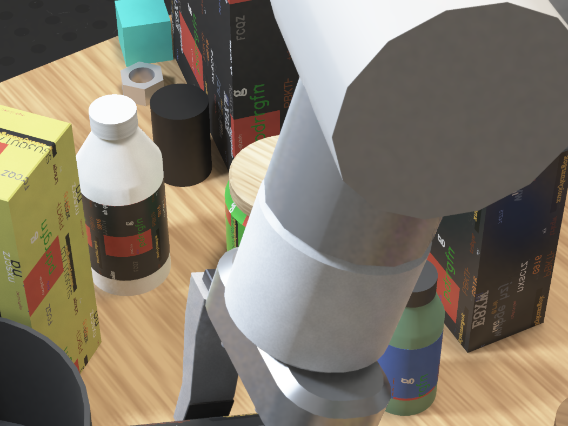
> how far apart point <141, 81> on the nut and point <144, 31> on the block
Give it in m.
0.041 m.
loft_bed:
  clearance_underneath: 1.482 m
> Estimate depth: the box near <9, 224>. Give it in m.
0.758 m.
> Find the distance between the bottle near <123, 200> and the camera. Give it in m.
0.892 m.
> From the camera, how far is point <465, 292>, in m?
0.886 m.
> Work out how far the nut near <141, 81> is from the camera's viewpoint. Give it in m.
1.122 m.
